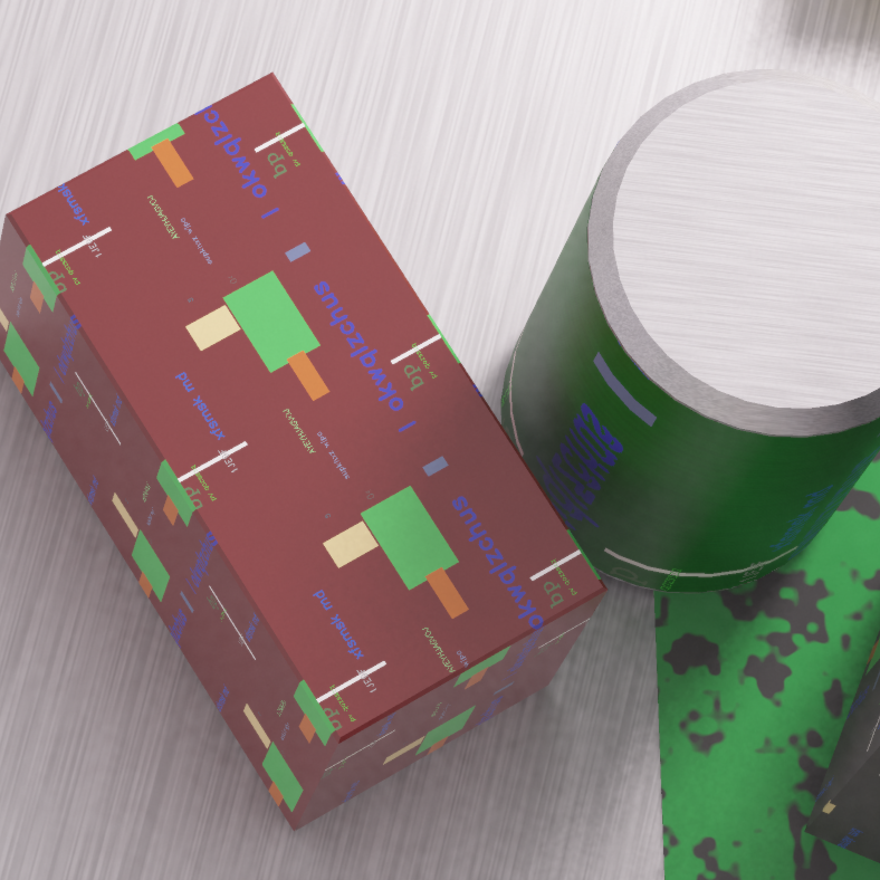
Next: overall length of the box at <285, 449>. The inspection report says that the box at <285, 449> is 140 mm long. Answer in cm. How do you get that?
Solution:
Physical size: about 14.0 cm (your figure)
Answer: 14.0 cm
